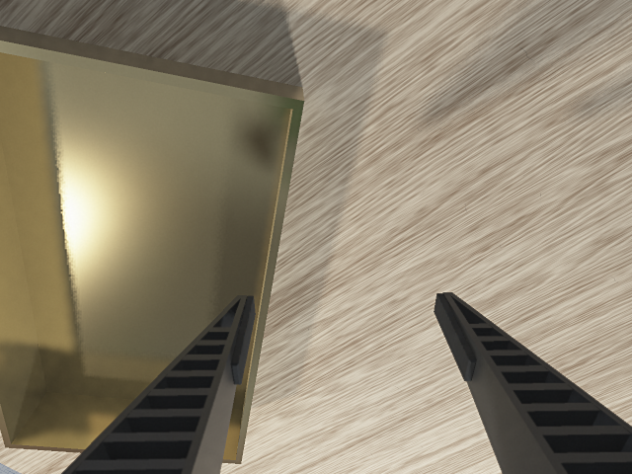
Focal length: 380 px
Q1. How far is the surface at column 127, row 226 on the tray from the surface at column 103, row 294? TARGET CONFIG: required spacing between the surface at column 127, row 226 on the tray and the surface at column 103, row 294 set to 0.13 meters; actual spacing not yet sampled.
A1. Roughly 0.05 meters.

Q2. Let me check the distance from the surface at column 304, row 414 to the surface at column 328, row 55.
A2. Roughly 0.24 meters.

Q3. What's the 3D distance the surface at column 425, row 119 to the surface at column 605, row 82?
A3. Roughly 0.09 meters.

